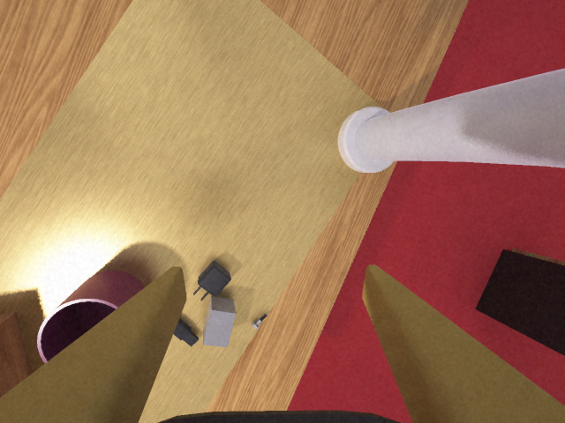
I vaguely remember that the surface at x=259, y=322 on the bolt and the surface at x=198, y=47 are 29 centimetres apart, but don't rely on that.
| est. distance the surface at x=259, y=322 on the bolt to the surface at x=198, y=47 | 36.8 centimetres |
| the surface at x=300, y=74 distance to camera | 39.6 centimetres |
